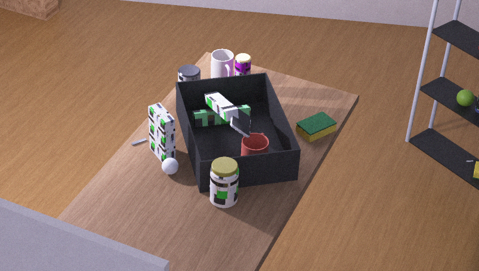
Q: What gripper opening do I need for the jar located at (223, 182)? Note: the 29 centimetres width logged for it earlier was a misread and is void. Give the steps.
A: Depth: about 240.8 cm
Edge pixels: (210, 182), (238, 182)
Apparent size = 238 - 210 = 28 px
Focal length: about 850 px
True size = depth * apparent size / focal length = 240.8 * 28 / 850 = 7.9 cm
